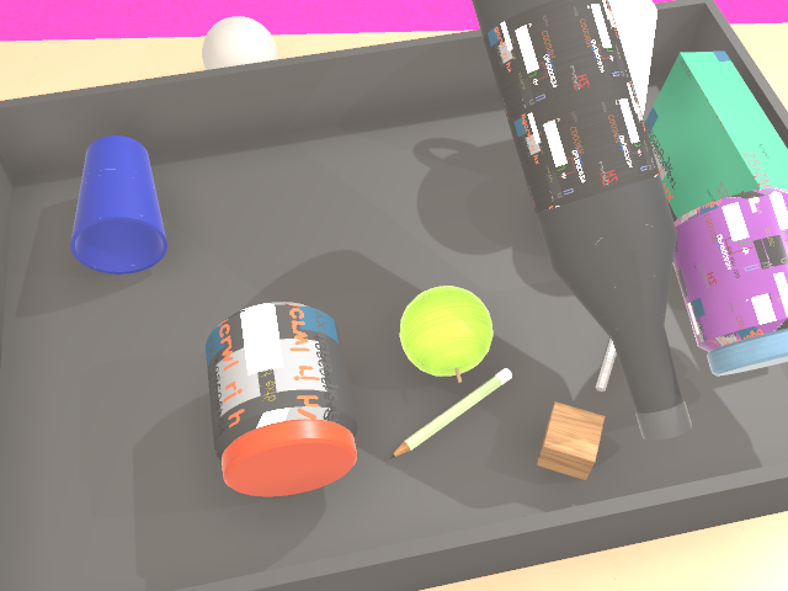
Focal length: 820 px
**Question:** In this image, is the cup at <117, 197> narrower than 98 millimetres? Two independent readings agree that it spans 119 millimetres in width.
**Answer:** no

